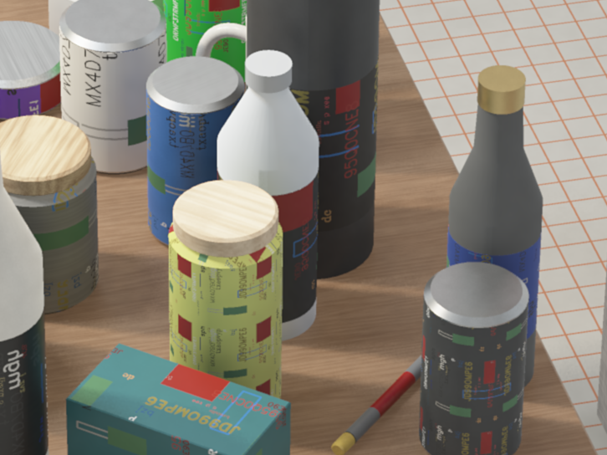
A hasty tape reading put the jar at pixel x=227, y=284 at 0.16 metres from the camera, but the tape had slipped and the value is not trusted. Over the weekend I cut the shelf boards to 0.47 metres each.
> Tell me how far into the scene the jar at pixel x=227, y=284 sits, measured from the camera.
2.64 metres
